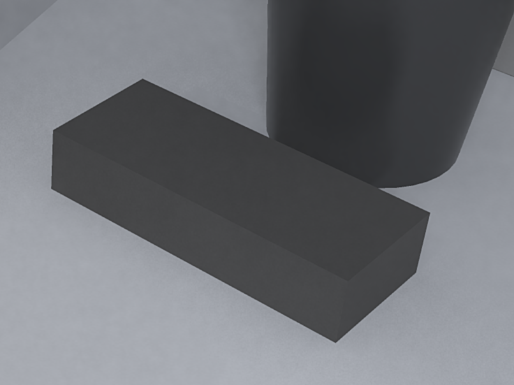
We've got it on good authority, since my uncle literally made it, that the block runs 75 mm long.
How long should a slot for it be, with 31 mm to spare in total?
That would be 106 mm.
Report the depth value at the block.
263 mm from the camera.
